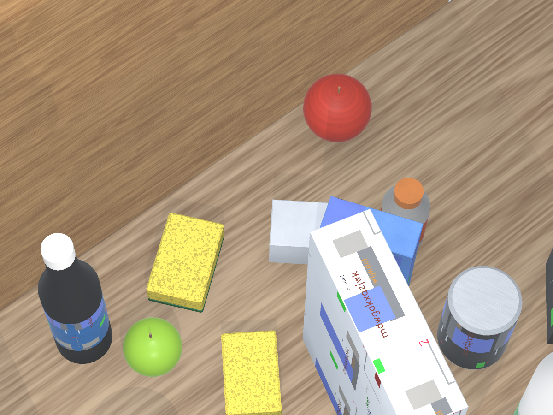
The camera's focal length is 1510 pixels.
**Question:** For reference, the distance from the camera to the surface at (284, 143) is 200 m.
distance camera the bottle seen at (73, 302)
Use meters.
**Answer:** 1.44 m.

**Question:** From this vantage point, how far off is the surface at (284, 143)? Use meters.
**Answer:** About 1.69 m, going by the photo. Is 200 m a typo?

